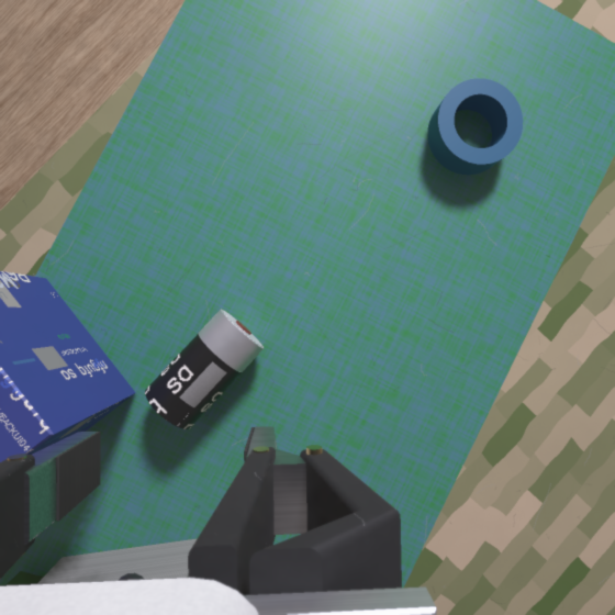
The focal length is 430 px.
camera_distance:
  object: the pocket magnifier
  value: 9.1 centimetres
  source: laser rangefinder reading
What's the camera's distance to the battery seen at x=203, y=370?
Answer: 22.4 centimetres
